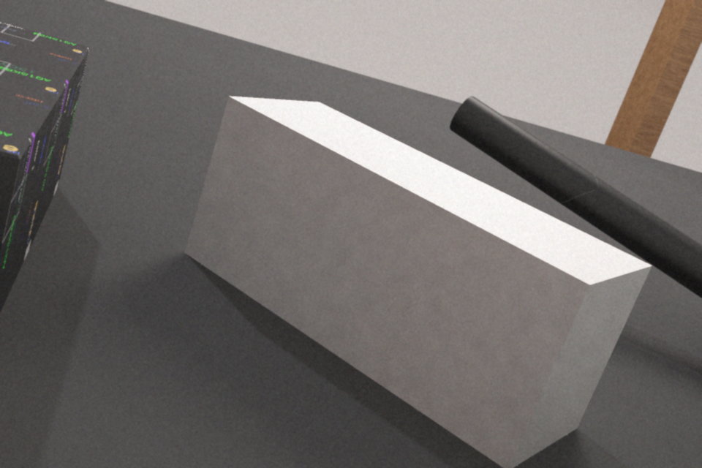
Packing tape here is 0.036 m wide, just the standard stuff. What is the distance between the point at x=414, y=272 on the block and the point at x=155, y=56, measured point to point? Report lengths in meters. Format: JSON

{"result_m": 0.469}

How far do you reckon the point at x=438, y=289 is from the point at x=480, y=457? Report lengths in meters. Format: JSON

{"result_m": 0.056}

